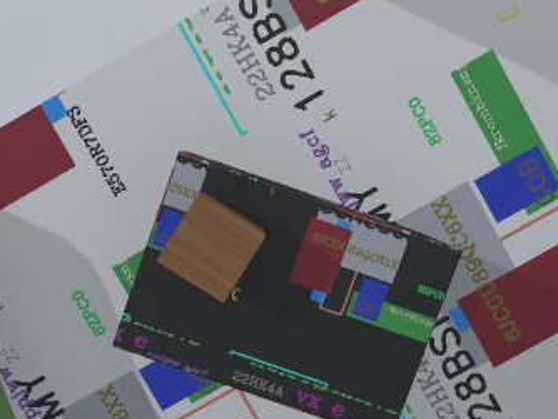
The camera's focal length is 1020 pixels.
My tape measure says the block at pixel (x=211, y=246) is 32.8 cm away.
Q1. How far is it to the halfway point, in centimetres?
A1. 16.4 cm

